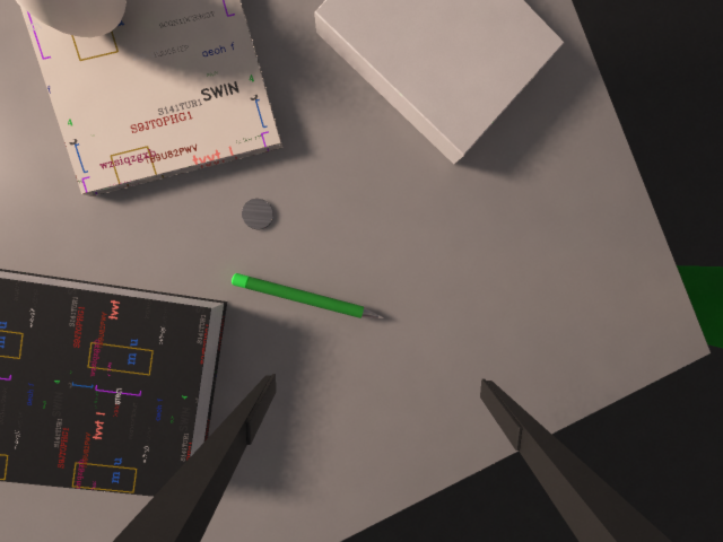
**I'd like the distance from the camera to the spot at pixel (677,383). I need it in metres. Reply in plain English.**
The distance from the camera to the spot at pixel (677,383) is 1.263 metres.

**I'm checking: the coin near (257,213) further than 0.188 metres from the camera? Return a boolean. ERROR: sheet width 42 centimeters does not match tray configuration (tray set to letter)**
True

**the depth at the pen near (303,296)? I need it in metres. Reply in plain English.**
The camera sees the pen near (303,296) at a depth of 0.222 metres.

